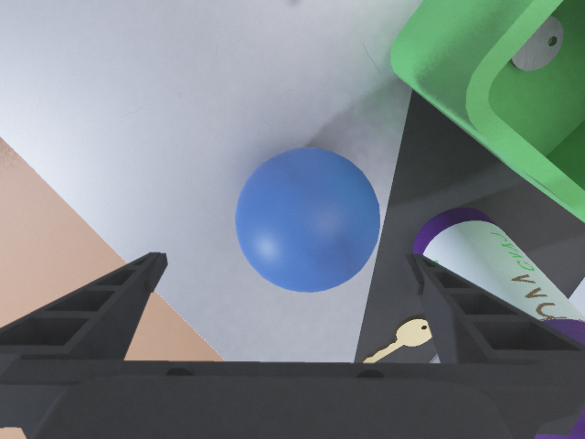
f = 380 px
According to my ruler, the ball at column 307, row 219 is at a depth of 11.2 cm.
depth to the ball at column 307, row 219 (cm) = 11.2
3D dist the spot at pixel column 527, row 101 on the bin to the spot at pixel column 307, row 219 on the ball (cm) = 9.8
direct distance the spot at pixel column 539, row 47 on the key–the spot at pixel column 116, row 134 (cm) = 15.4
